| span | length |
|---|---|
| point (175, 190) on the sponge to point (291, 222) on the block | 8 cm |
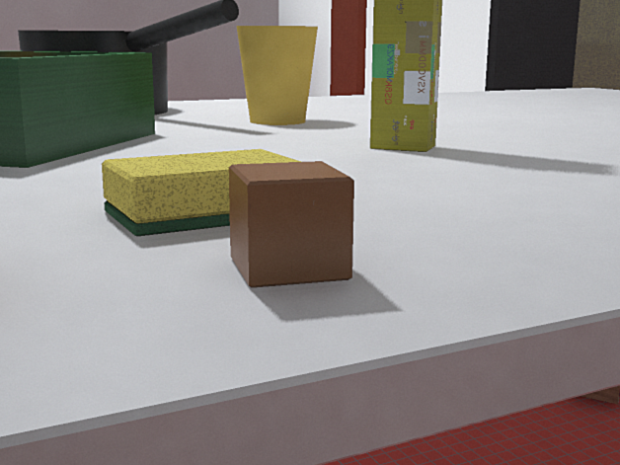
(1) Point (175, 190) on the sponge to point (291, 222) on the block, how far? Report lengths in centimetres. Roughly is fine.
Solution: 8 cm
